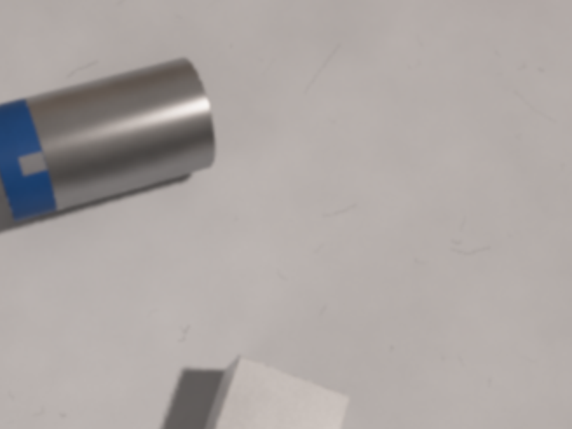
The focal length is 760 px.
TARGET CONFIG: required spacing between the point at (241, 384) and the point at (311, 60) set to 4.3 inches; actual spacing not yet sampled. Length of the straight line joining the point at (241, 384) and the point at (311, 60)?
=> 4.7 inches.
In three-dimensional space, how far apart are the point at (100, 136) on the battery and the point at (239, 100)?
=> 2.5 inches.
